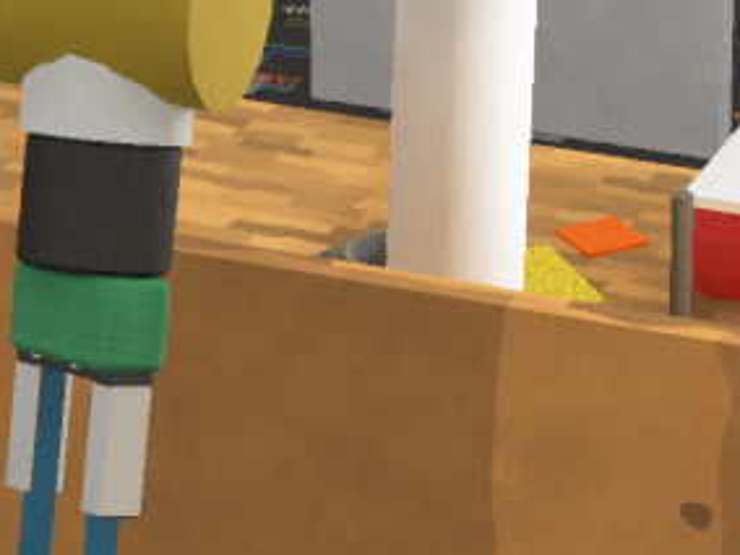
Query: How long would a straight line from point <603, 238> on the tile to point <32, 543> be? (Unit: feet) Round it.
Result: Somewhere around 4 ft.
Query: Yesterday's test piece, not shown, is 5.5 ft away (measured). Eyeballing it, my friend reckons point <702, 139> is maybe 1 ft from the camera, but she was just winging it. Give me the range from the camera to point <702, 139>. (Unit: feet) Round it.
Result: The camera is 16 ft from point <702, 139>.
